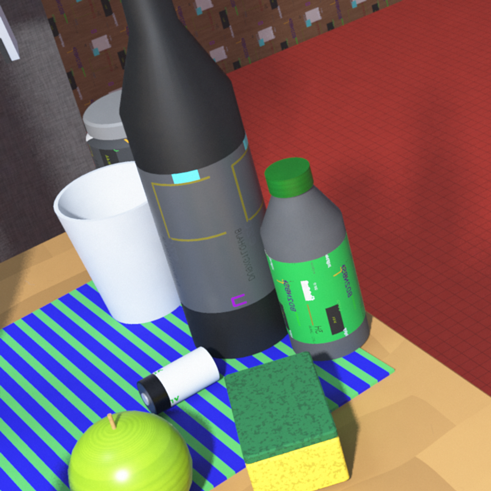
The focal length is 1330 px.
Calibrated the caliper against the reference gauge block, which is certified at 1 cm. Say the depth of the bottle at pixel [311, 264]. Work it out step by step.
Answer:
Physical span: about 5.4 cm
Edge pixels: (270, 268), (350, 248)
Span in pixels = sqrt((350 - 270)^2 + (268 - 248)^2) = 82 px
Distance = focal length * physical span / span in pixels = 1330 * 5.4 / 82 = 87.6 cm
